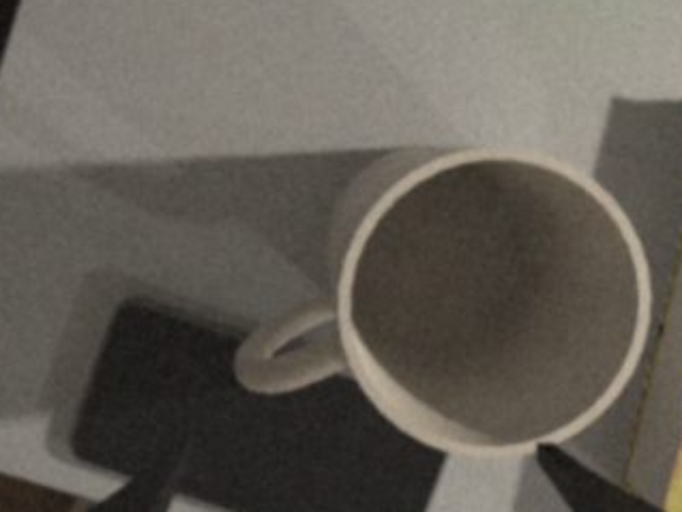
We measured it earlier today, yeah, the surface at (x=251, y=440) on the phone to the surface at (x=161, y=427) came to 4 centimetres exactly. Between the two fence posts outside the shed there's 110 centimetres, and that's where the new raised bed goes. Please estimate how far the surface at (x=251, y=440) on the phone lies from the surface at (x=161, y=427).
4 centimetres
